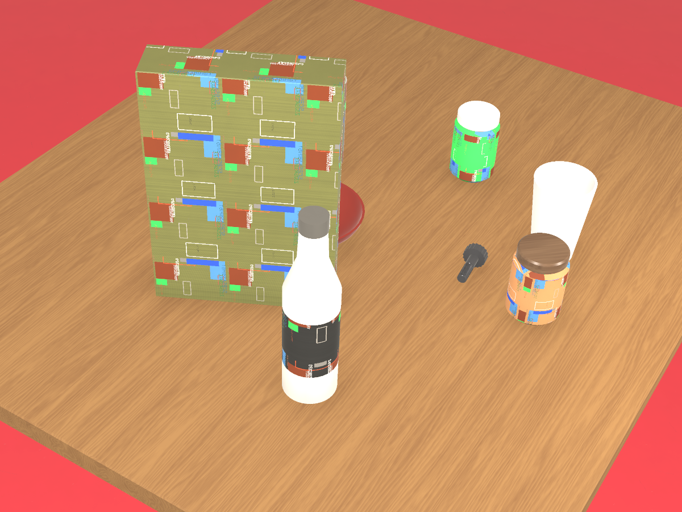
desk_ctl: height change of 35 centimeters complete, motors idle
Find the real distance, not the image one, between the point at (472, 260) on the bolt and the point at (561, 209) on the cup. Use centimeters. 12.3 centimeters.
